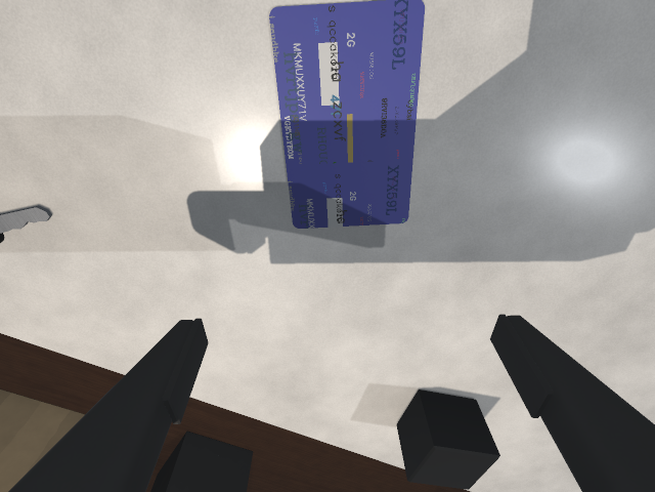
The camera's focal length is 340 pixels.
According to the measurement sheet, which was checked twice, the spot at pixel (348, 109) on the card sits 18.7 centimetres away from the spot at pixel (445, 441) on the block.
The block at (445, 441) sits 19.8 centimetres from the camera.
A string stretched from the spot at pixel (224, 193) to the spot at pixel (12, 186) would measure 9.3 centimetres.
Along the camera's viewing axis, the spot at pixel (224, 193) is 15.5 centimetres out.
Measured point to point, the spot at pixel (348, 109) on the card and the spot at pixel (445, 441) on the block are 18.7 centimetres apart.
